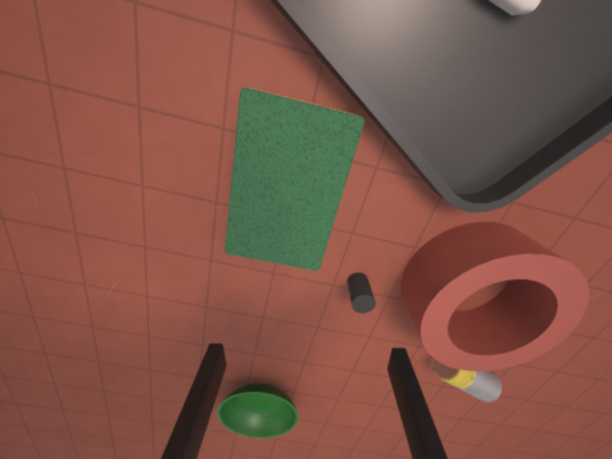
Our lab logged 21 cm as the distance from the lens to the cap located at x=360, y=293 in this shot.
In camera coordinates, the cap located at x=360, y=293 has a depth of 21 cm.
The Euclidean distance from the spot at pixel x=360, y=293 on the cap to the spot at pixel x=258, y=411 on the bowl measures 24 cm.
